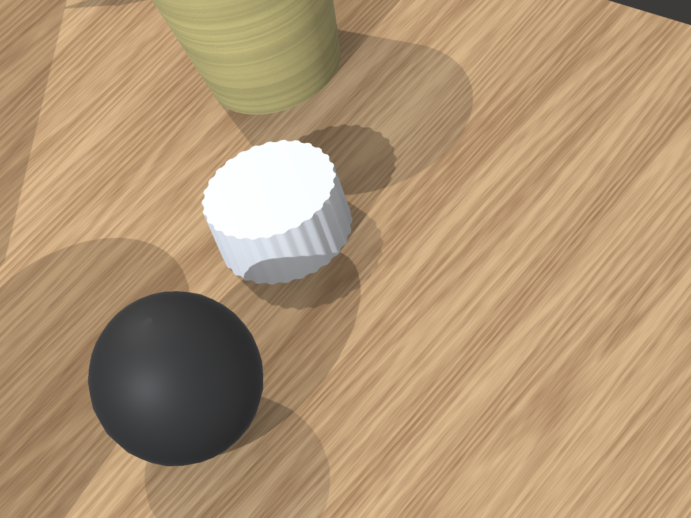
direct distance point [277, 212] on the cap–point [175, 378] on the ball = 4in.
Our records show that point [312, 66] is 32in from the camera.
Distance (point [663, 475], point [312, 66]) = 10in.
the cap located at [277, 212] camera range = 29in.
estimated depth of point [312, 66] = 32in.
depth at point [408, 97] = 32in.
